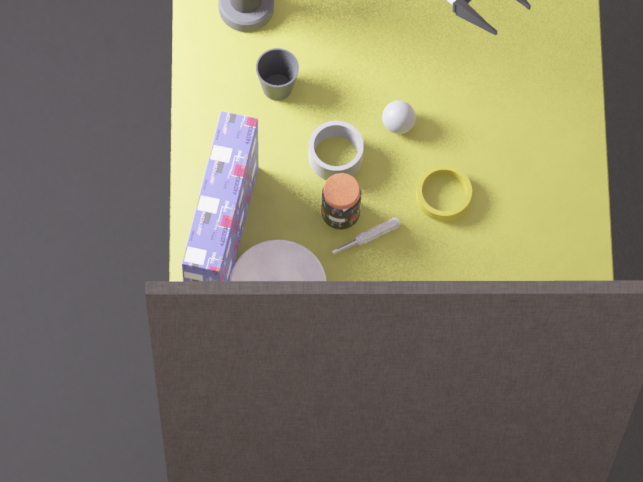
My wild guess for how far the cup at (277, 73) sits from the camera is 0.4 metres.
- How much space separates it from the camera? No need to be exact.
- About 4.7 metres
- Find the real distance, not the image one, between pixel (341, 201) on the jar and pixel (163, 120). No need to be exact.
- About 1.3 metres
